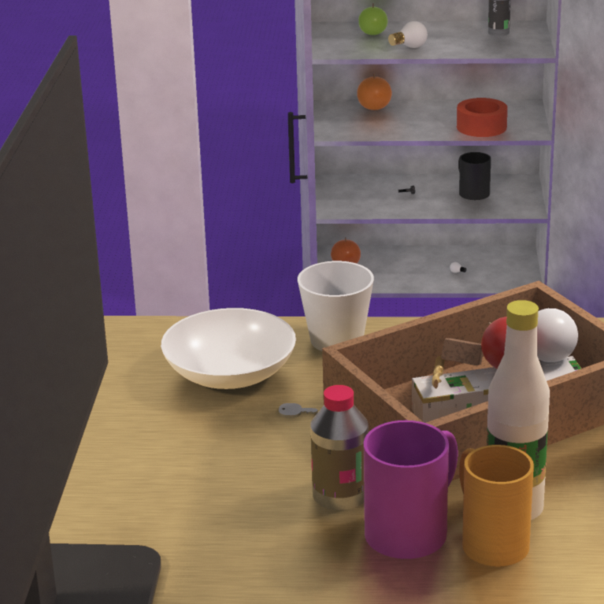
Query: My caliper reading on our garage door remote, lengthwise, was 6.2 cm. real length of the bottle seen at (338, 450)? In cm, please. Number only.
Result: 13
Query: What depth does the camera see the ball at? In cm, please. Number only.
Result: 179
